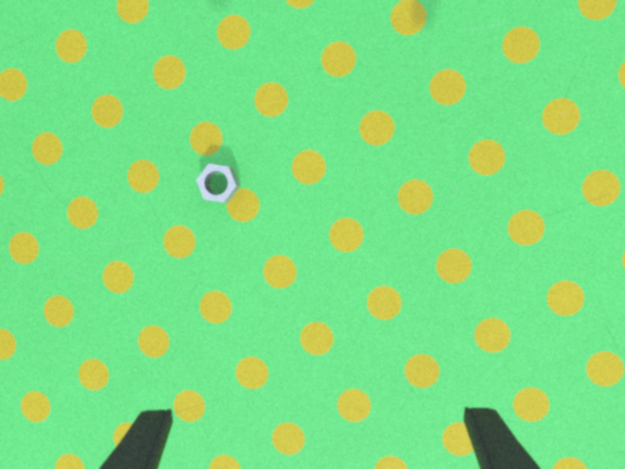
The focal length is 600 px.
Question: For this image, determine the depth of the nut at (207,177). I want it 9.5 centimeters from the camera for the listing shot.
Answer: approximately 27 centimeters

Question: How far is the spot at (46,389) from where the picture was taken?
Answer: approximately 29.3 centimeters

